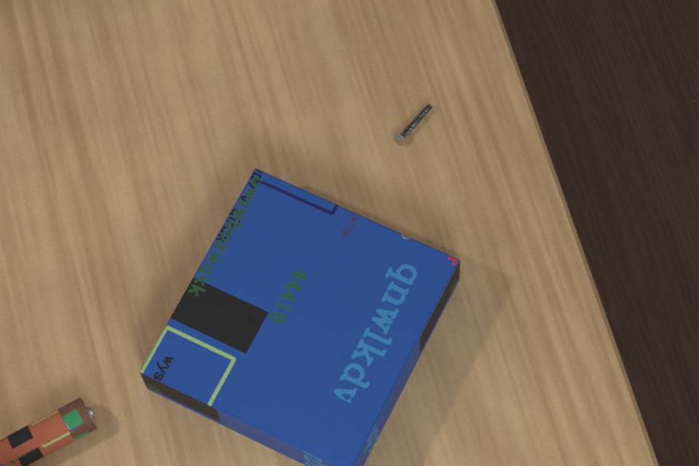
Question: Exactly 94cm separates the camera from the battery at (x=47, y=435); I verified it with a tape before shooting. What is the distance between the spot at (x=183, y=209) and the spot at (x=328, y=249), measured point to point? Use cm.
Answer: 9cm

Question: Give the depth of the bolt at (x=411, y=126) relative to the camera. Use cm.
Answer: 100.9cm

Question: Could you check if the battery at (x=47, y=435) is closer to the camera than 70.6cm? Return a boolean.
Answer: False

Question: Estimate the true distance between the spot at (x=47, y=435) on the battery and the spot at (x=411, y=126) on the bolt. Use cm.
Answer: 24.6cm

